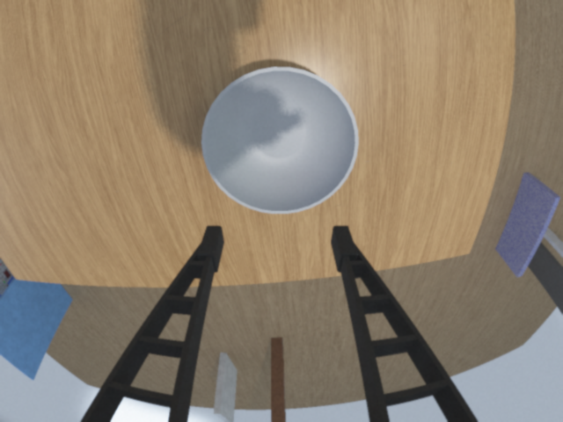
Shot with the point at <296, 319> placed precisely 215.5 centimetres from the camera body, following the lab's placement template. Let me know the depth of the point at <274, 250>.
38.6 centimetres
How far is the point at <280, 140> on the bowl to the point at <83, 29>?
28.6 centimetres
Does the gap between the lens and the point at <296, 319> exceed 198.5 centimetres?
yes
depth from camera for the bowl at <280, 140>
29 centimetres
